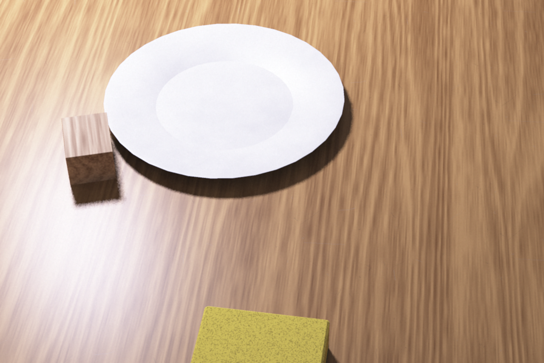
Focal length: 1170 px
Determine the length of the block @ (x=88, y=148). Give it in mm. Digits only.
69
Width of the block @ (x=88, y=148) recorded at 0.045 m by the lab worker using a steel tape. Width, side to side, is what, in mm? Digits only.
45
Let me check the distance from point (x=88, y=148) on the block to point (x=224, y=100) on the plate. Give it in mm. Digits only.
171
